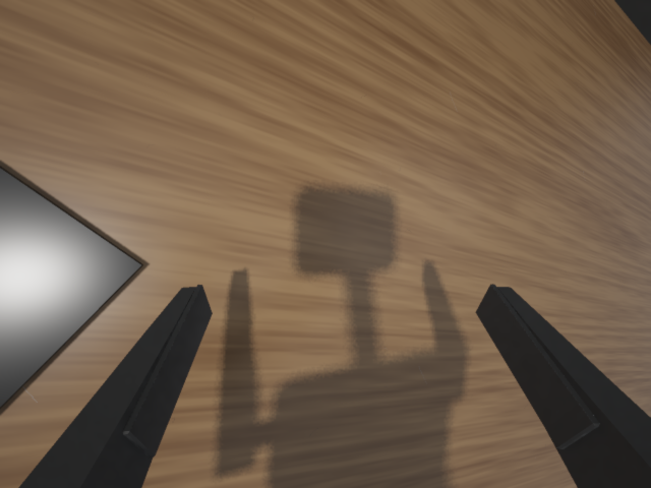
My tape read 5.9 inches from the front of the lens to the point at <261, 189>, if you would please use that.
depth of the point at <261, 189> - 5.9 inches
